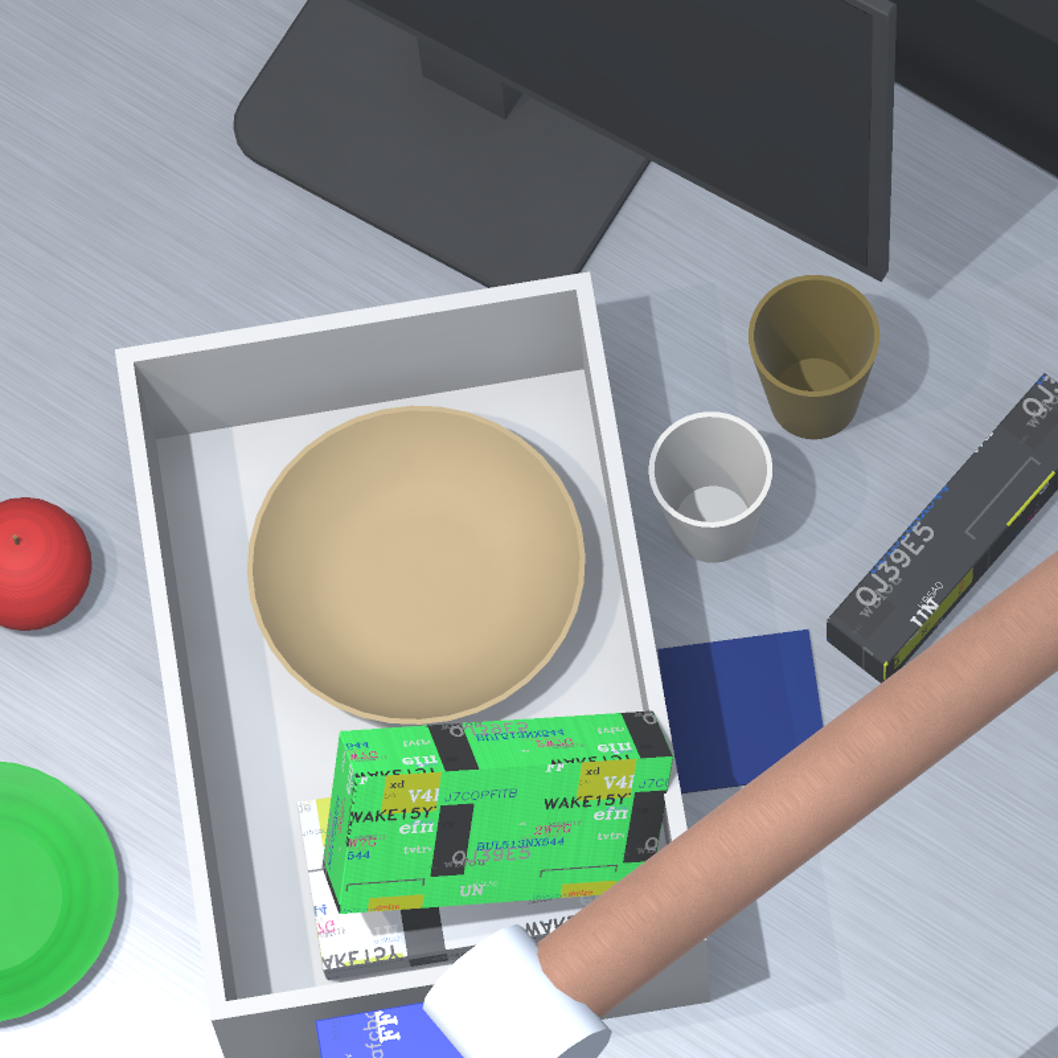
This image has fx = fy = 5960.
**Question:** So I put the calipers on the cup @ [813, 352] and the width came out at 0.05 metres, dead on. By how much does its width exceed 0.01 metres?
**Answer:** 0.04 metres

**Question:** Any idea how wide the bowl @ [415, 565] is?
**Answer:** 0.14 metres

